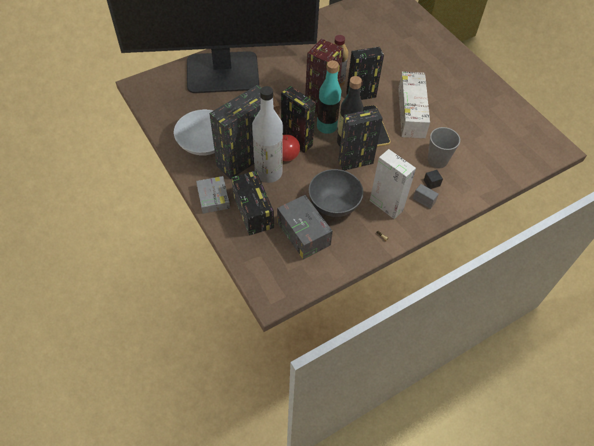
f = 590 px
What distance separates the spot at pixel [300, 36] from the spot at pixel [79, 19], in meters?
1.82 m.
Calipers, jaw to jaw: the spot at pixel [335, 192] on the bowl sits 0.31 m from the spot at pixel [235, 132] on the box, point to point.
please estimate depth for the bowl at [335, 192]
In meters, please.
1.57 m.
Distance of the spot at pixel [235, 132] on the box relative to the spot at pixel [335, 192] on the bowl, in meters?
0.31 m.
